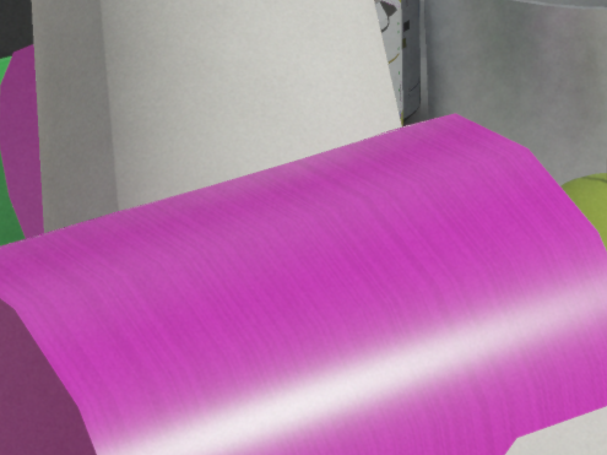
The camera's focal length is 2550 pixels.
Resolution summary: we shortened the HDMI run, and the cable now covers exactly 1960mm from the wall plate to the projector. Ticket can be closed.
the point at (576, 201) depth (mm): 993
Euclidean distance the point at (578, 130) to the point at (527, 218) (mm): 661
